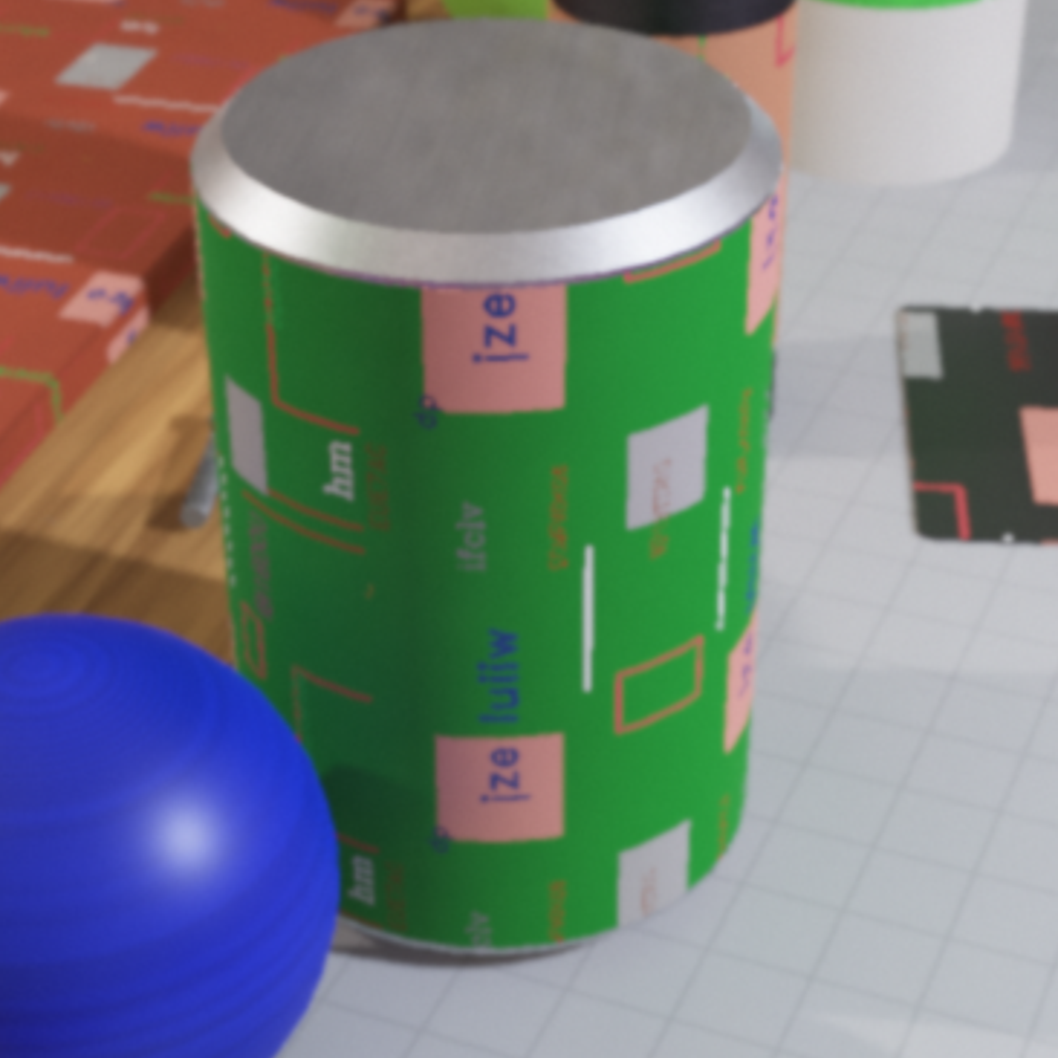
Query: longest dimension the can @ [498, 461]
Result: 126 mm
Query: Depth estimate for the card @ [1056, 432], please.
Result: 459 mm
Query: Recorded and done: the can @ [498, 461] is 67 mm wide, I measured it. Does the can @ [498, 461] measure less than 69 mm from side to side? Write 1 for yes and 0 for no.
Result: 1
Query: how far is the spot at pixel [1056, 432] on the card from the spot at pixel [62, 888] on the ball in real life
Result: 235 mm
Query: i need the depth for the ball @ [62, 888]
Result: 262 mm
